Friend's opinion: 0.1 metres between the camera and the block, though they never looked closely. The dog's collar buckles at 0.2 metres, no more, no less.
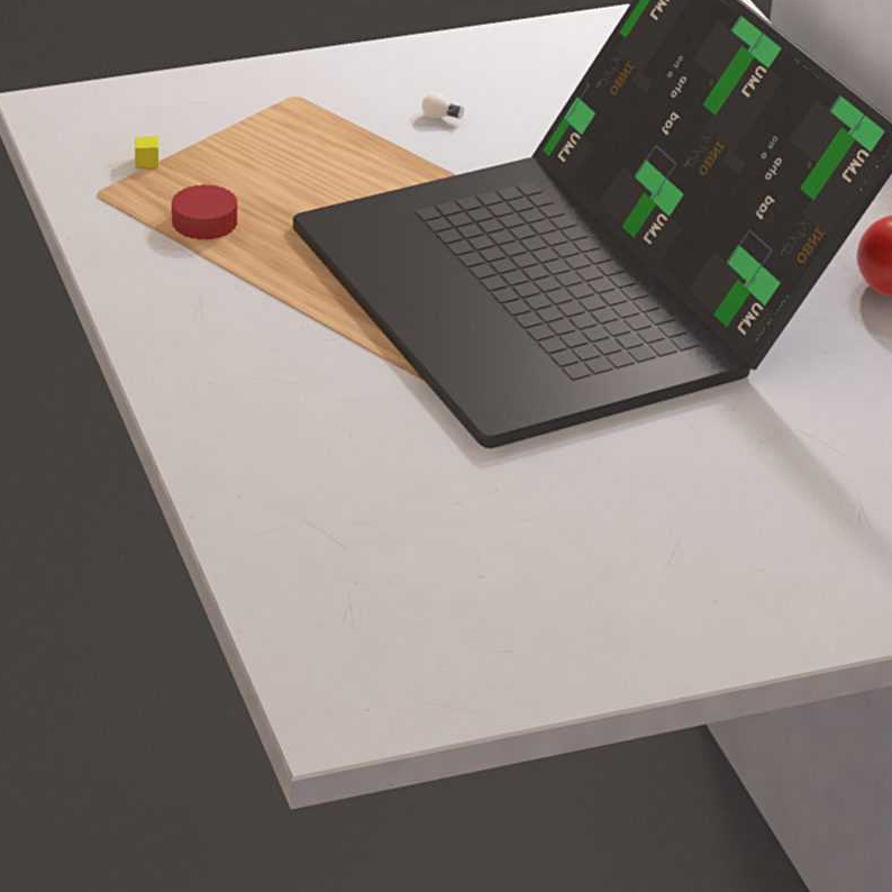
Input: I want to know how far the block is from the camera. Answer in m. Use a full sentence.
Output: The depth of the block is 2.42 metres.
